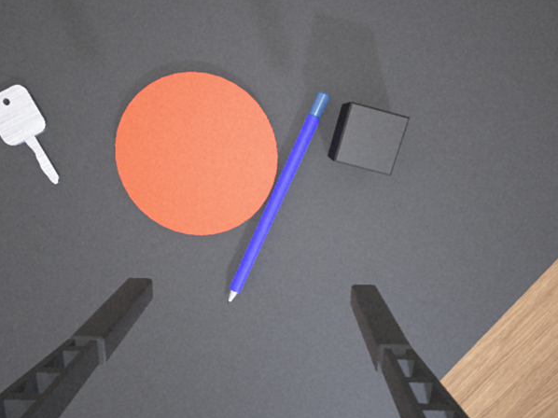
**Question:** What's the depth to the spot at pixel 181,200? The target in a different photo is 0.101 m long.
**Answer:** Close to 0.207 m.

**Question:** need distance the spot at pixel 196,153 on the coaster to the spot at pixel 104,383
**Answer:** Just about 0.17 m.

